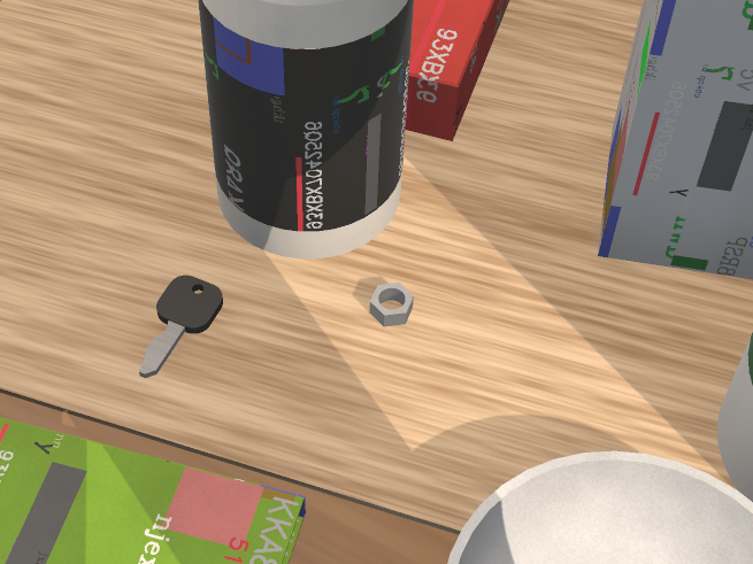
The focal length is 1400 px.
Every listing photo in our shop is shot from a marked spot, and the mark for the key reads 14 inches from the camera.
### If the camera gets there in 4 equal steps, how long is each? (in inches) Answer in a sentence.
That comes to 3.5 inches.

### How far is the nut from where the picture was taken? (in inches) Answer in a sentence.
Seen from the camera, the nut lies at a depth of 14.1 inches.

